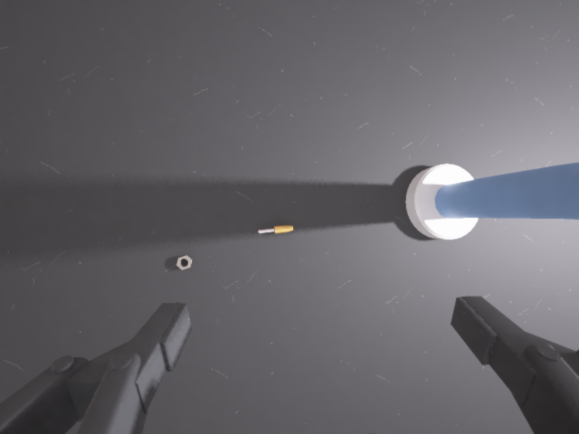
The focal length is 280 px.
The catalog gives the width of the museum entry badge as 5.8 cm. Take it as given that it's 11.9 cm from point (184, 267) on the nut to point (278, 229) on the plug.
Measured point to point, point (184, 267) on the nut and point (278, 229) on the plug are 11.9 cm apart.
